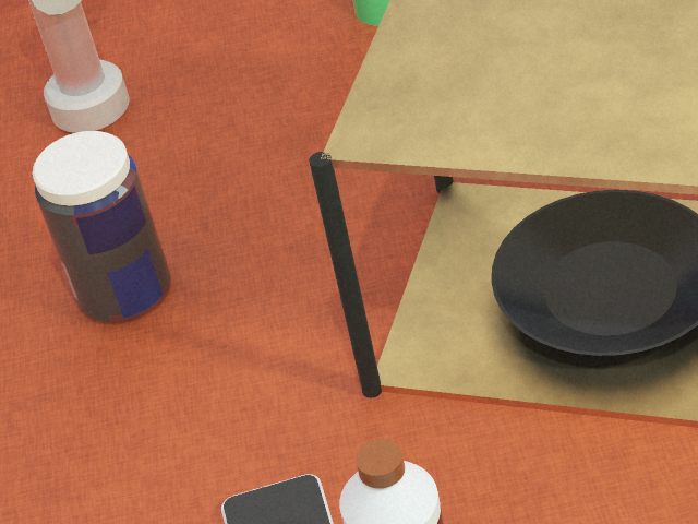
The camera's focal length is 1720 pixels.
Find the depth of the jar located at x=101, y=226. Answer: I'd say 1.34 m.
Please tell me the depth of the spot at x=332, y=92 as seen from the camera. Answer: Approximately 1.59 m.
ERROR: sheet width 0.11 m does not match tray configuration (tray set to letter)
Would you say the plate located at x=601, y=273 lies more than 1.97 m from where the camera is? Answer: no
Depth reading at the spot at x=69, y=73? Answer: Looks like 1.58 m.
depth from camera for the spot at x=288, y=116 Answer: 1.58 m, roughly.
